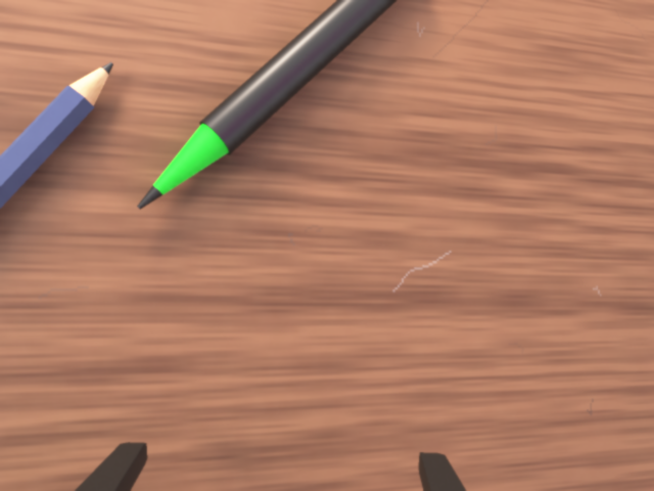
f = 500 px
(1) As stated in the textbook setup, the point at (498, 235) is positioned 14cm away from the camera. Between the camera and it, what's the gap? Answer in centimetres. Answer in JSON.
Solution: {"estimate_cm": 14}
